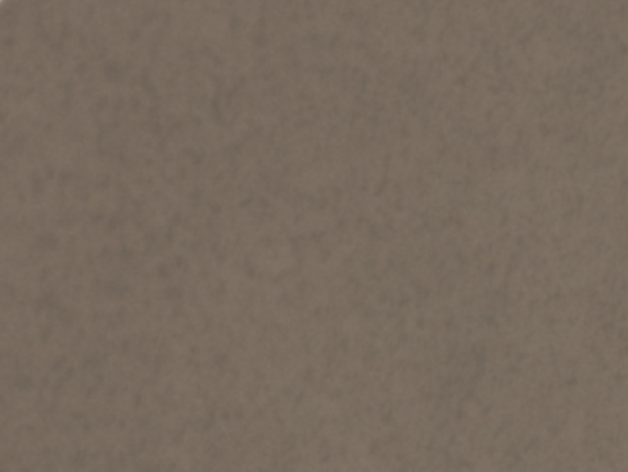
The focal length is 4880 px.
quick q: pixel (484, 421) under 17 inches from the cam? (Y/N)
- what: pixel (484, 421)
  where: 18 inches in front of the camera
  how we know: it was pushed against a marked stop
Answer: N
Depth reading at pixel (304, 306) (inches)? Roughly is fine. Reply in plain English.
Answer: 16 inches from the camera.
